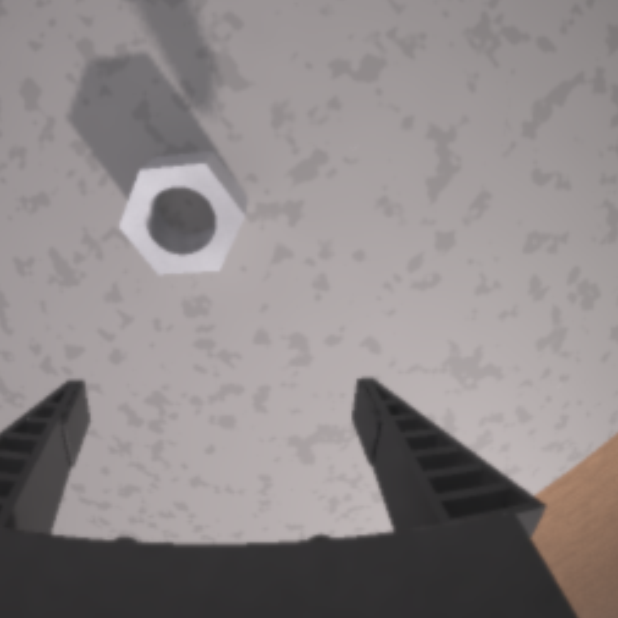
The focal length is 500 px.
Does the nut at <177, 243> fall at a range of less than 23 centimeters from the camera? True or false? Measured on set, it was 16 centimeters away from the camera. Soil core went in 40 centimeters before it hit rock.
True
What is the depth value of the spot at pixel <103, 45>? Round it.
The camera is 13 centimeters from the spot at pixel <103, 45>.
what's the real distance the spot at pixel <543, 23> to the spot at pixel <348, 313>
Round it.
It comes to 13 centimeters.
